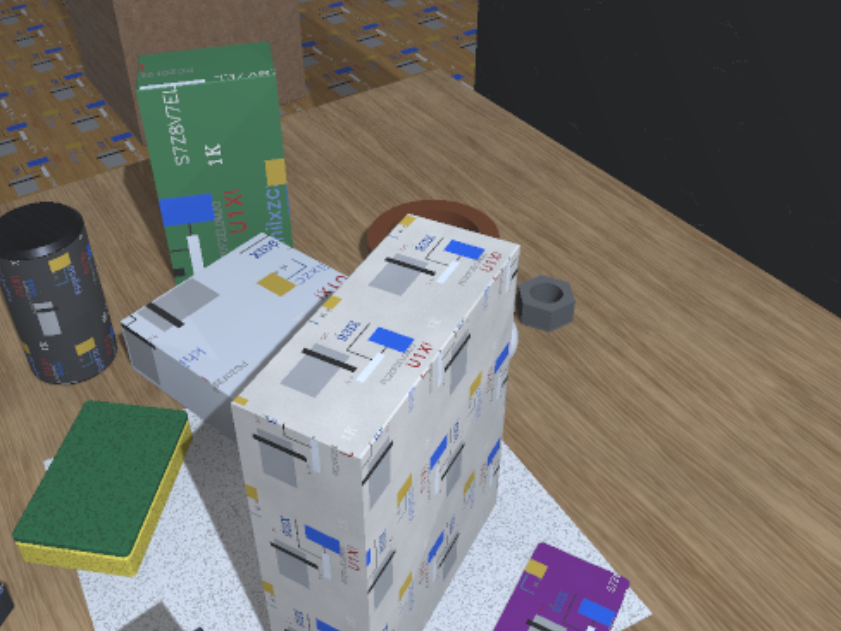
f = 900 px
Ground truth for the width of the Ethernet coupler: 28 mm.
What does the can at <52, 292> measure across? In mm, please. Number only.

63

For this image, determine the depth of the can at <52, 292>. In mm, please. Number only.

607

